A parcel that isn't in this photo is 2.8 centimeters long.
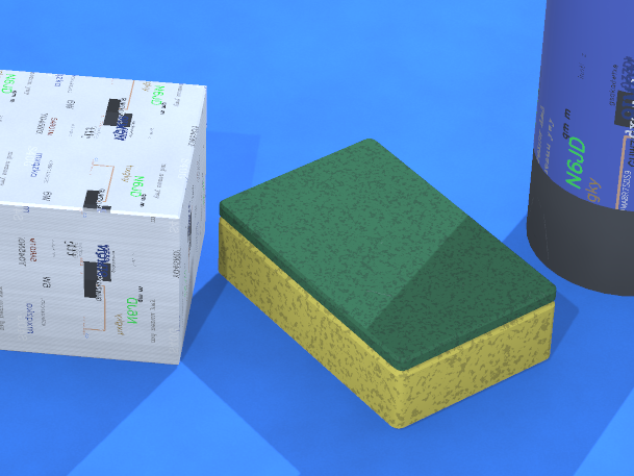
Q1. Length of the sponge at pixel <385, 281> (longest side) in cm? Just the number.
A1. 11.7

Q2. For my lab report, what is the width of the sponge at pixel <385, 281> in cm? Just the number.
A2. 7.9

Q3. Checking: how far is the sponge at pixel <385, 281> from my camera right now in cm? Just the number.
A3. 118

